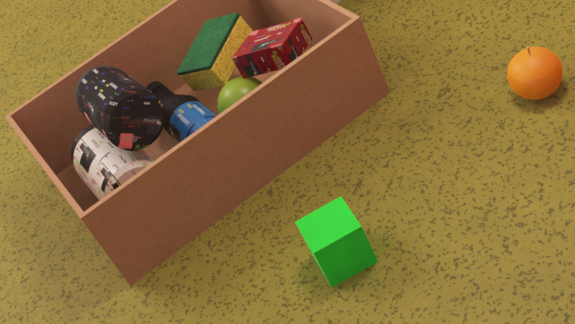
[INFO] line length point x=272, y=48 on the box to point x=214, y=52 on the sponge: 97mm.
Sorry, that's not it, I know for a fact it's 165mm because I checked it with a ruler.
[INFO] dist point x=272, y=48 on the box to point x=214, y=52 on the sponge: 165mm.
